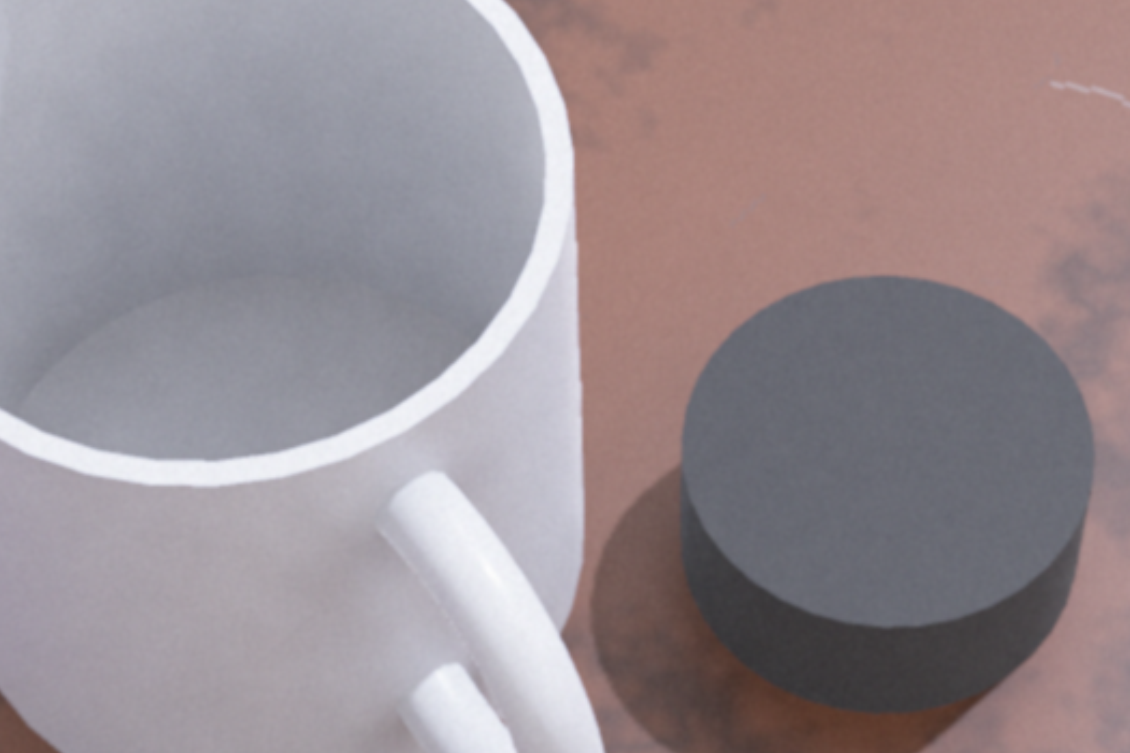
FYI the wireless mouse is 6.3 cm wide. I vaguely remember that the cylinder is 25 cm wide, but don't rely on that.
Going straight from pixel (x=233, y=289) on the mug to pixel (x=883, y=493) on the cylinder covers 10.1 cm.
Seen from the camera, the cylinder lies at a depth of 51.4 cm.
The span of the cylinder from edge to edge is 5.3 cm.
